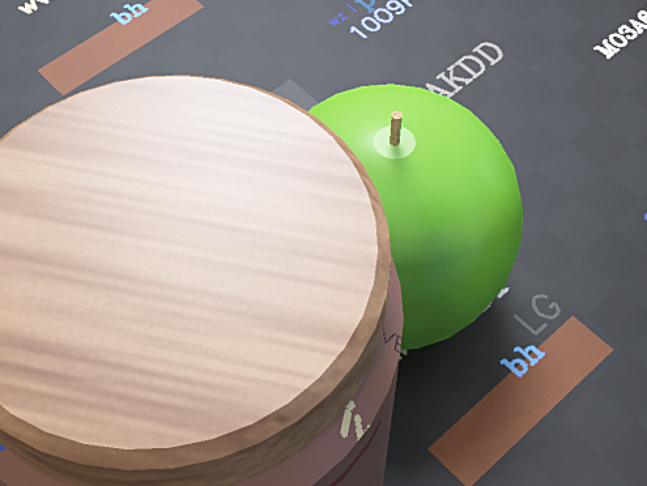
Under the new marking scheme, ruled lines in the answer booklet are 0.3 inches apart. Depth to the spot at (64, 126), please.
approximately 6.6 inches

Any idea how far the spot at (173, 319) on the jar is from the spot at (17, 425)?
approximately 1 inch

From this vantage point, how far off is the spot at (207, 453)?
approximately 5.5 inches

